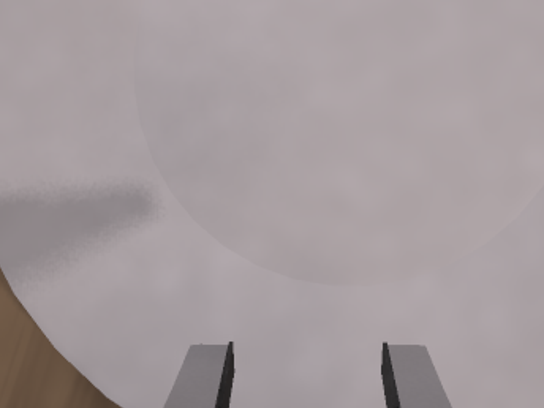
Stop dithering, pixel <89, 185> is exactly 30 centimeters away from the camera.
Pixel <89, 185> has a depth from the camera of 30 centimeters.
